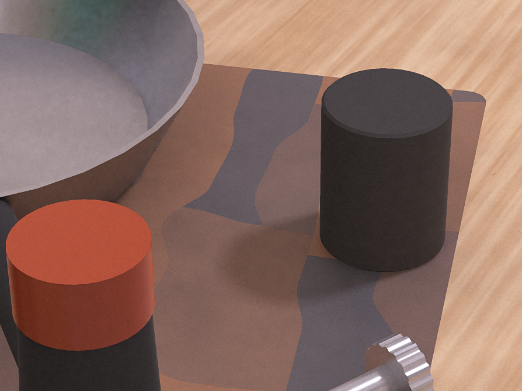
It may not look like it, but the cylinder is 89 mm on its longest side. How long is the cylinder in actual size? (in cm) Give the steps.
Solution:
Physical span ≈ 8.9 cm (as stated)
Answer: 8.9 cm
